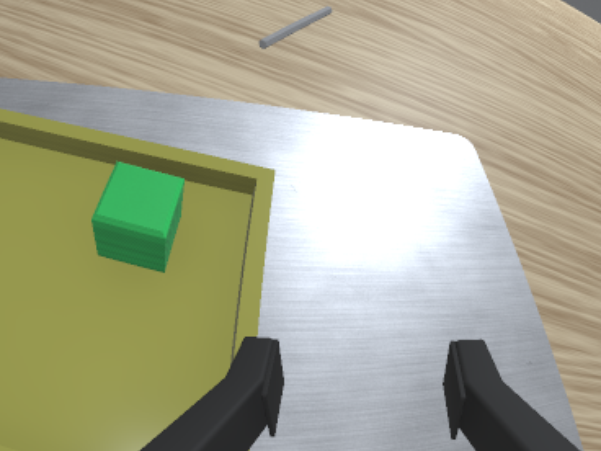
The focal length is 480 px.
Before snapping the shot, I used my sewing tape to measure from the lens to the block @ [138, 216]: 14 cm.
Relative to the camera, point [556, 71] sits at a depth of 35 cm.
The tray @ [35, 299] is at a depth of 14 cm.
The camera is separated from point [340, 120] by 23 cm.
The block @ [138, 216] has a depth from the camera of 14 cm.
